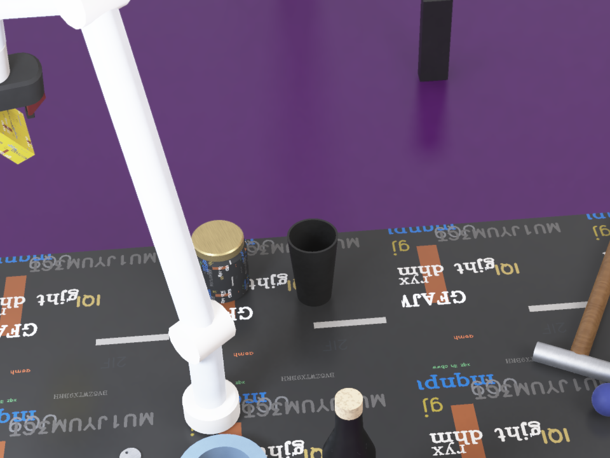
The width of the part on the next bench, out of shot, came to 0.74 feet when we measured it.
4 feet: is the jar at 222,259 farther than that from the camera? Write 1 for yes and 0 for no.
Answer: 1
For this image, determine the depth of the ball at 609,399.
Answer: approx. 5 feet
